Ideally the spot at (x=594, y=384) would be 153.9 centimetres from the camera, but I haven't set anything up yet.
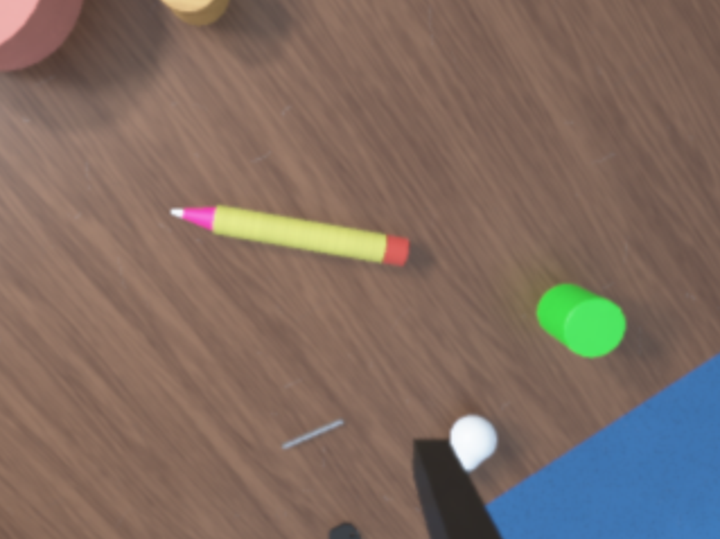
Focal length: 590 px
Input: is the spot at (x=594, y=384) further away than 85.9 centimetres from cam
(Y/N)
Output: N
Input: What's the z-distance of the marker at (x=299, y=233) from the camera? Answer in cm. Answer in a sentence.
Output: I'd say 34.6 centimetres.
